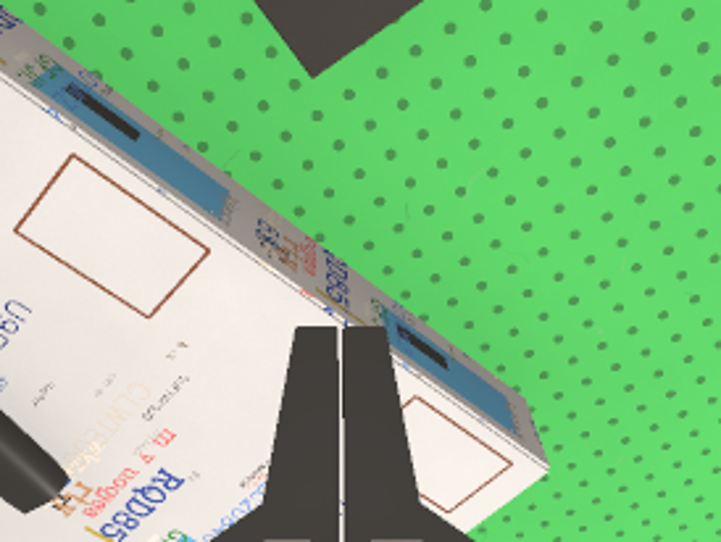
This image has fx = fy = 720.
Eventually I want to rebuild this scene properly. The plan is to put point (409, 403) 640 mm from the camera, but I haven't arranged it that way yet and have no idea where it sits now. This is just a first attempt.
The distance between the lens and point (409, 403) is 193 mm.
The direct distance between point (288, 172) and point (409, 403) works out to 69 mm.
